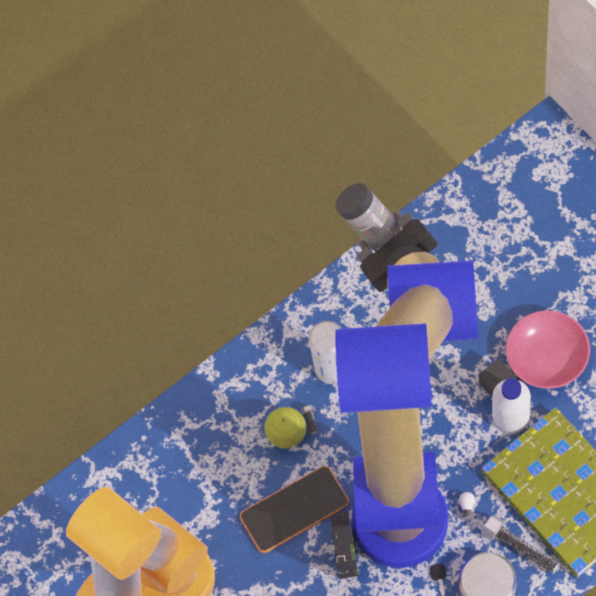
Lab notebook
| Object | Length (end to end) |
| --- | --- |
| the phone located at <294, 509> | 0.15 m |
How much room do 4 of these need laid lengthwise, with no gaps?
0.6 m
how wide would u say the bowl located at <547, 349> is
0.12 m
